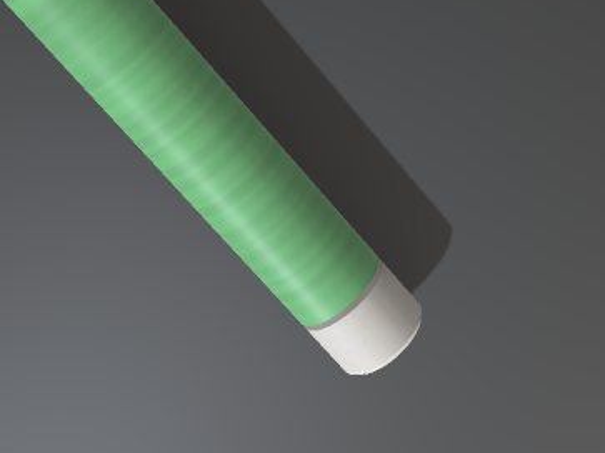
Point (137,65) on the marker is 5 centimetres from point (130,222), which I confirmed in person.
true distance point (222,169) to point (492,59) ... 6 centimetres.
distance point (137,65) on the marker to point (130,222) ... 5 centimetres.
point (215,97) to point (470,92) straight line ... 5 centimetres.
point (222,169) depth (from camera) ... 26 centimetres.
